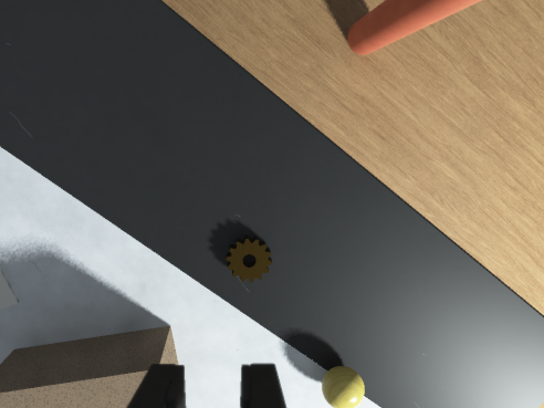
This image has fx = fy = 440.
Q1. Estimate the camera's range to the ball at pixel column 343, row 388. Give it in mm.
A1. I'd estimate 423 millimetres.

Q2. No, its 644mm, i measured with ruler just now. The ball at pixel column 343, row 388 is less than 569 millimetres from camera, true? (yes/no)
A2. No

